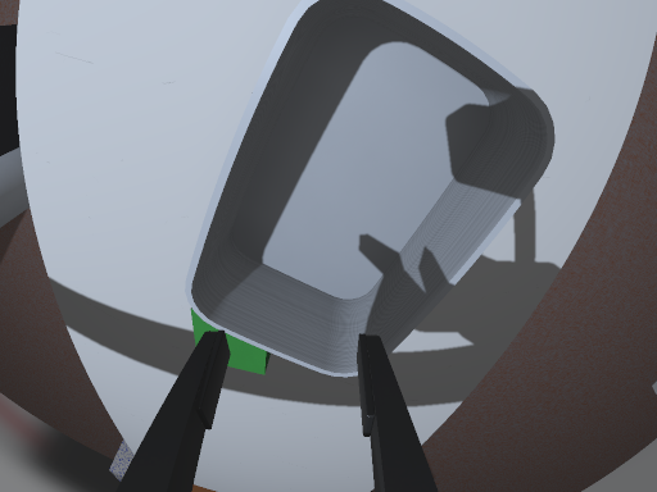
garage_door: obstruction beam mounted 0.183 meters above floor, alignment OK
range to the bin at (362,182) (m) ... 0.213
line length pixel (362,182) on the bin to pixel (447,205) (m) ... 0.056
